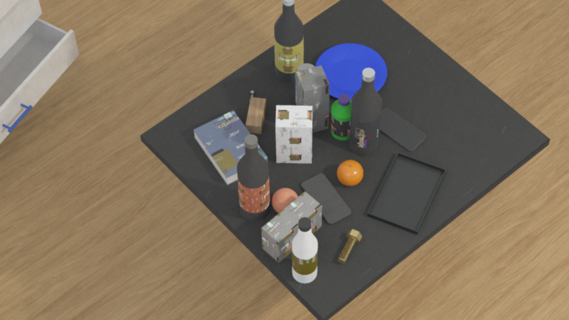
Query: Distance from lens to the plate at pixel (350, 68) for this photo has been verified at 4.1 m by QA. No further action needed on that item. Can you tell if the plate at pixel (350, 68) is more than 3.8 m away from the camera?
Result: yes
